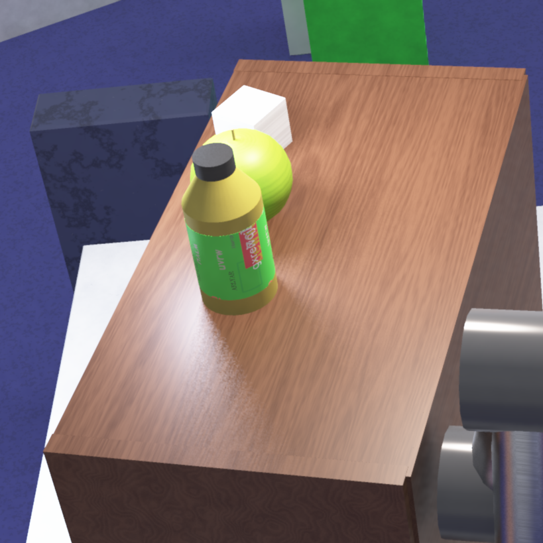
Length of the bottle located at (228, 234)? 0.4 feet
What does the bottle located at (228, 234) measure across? 0.2 feet
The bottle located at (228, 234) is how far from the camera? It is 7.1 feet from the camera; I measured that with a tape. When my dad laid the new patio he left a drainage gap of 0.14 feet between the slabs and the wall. 7.1 feet
